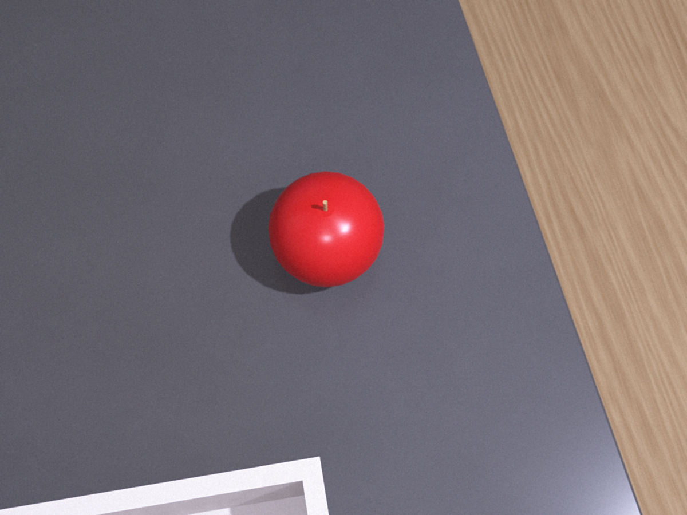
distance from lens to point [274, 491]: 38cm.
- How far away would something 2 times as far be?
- That would be 76cm.
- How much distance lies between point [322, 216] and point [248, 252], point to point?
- I get 6cm.
